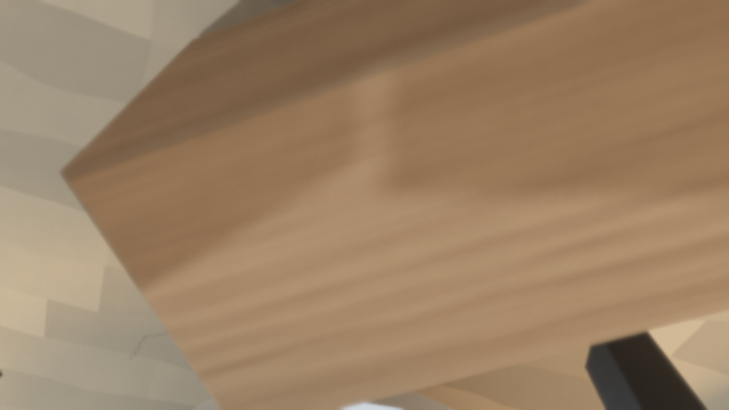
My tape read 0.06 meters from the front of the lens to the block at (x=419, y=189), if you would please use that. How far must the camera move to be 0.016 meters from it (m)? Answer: That would be 0.044 meters.
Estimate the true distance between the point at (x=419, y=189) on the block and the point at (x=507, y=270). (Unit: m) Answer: I get 0.015 meters.
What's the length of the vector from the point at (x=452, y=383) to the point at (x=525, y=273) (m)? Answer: 0.098 meters
